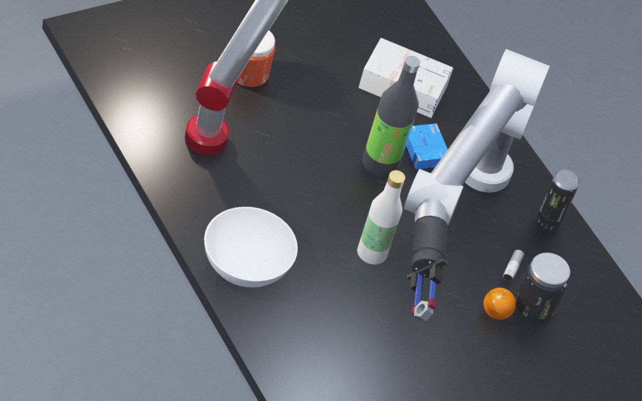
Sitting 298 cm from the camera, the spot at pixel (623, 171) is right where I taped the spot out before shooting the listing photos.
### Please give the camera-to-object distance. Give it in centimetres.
298 cm

